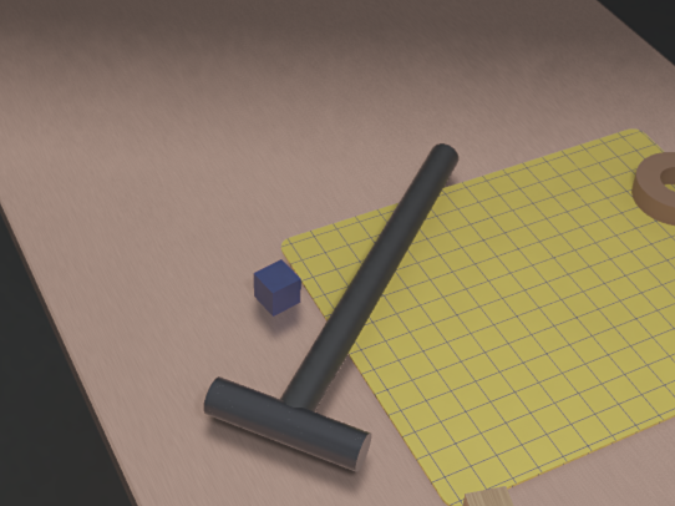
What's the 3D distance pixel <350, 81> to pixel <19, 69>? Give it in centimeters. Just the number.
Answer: 30.1
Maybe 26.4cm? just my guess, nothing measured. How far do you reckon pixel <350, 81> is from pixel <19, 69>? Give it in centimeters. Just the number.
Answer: 30.1
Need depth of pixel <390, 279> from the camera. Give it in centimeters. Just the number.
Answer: 86.8
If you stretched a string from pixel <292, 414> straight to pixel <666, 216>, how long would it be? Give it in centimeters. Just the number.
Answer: 36.3
